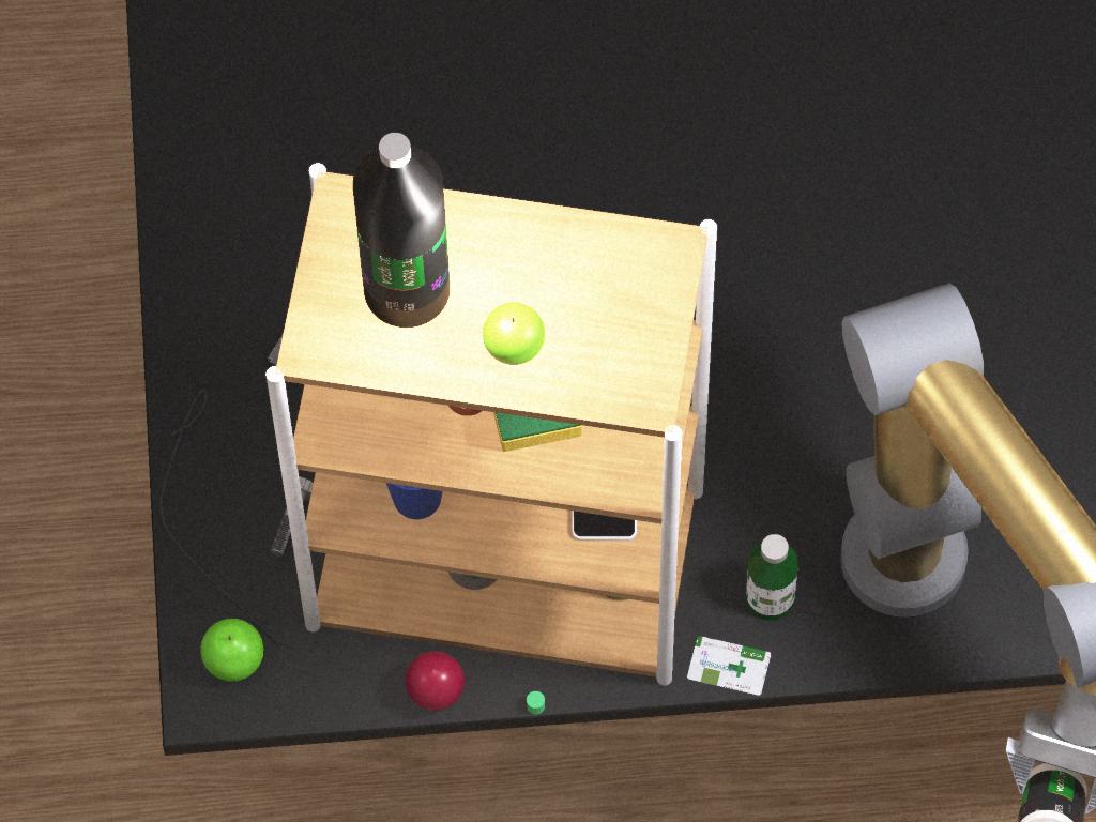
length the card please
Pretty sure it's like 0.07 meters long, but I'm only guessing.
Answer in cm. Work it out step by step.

Distance from the camera ≈ 524.1 cm
Edge pixels: (692, 657), (765, 674)
Span in pixels = √((765 - 692)² + (674 - 657)²) = 75 px
Focal length ≈ 4620 px
Actual span = distance from the camera × span in pixels / focal length = 524.1 × 75 / 4620 = 8.5 cm
